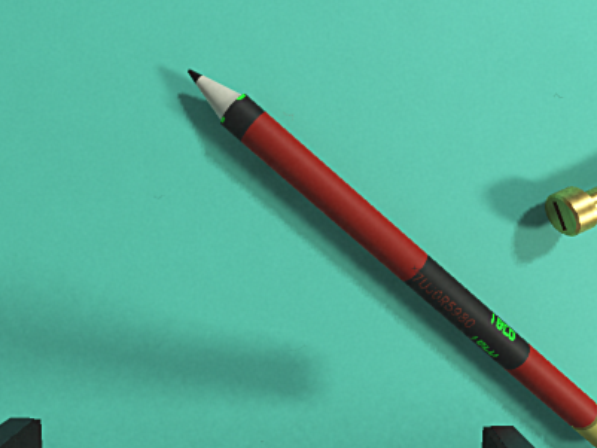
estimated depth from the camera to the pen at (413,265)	9 centimetres
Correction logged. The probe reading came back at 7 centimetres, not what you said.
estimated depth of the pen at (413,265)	7 centimetres
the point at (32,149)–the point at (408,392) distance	8 centimetres
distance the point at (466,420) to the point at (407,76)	7 centimetres
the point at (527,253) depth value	8 centimetres
